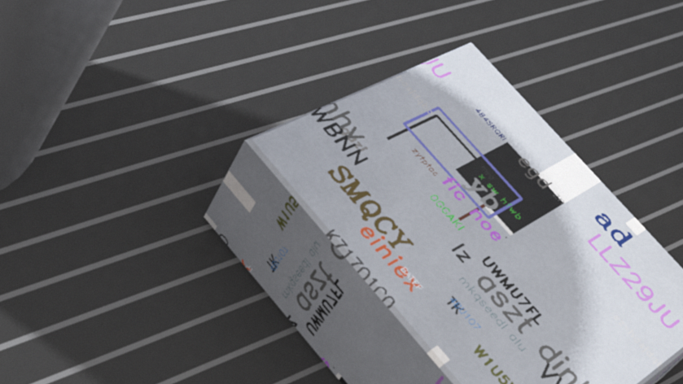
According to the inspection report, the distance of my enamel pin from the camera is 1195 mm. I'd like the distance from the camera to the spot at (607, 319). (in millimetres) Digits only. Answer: 277
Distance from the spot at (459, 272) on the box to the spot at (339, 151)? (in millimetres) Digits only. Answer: 34
